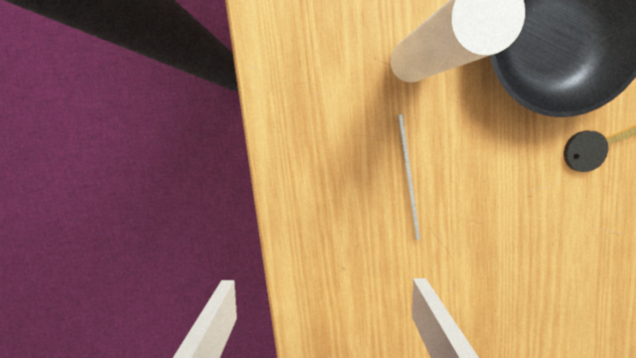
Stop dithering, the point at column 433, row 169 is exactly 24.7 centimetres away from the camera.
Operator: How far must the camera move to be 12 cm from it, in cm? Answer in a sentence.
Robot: Going by the figure you gave, it's 12.7 cm.
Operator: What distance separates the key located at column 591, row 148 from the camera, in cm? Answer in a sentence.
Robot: It's 24.4 cm away.
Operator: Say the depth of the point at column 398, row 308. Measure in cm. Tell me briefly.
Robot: Depth: 26.7 cm.
